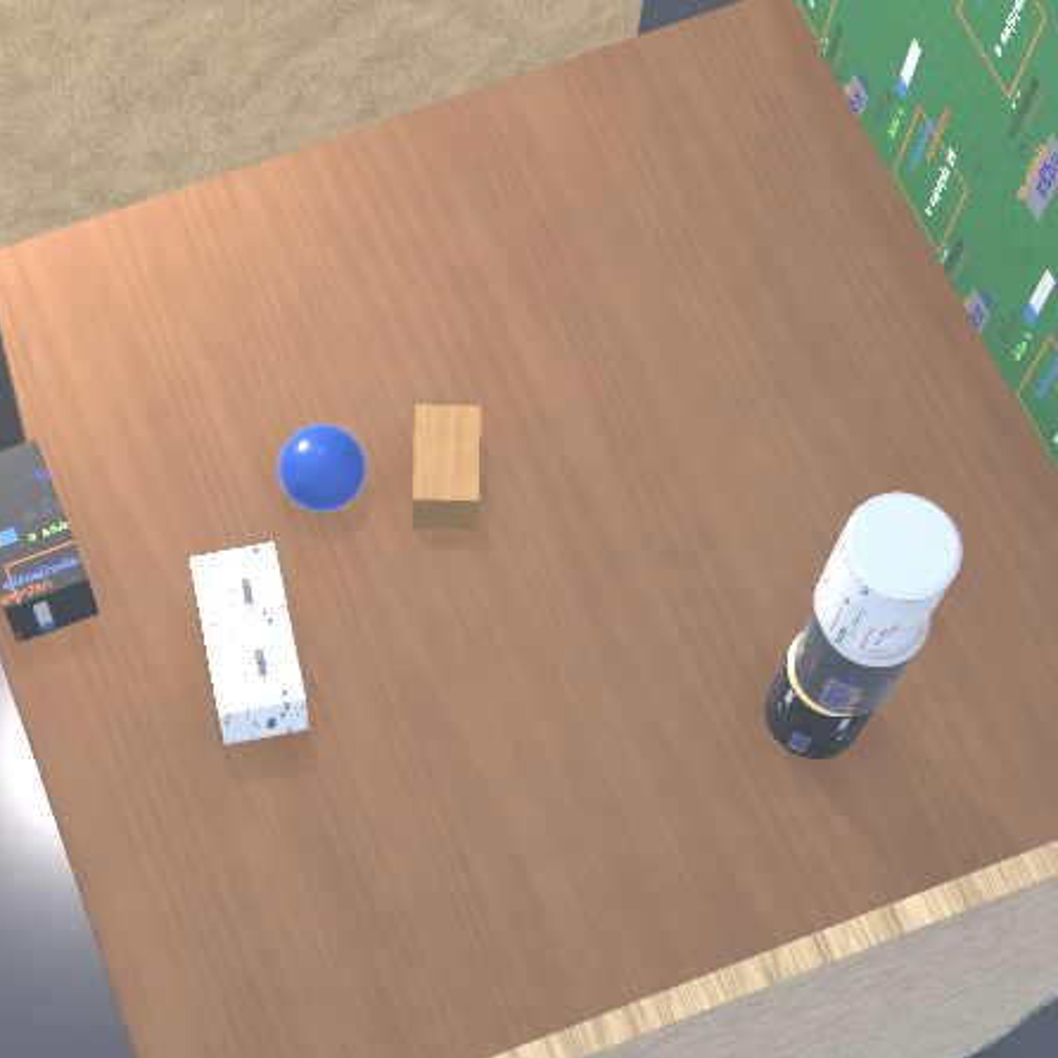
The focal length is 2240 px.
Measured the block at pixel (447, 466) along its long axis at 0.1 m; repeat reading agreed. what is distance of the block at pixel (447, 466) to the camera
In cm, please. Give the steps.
Real size ≈ 10.0 cm (your figure)
Edge pixels: (445, 406), (445, 527)
Size in the image = 527 - 406 = 121 px
Distance from the camera = focal length * real size / size in the image = 2240 * 10.0 / 121 = 185.1 cm
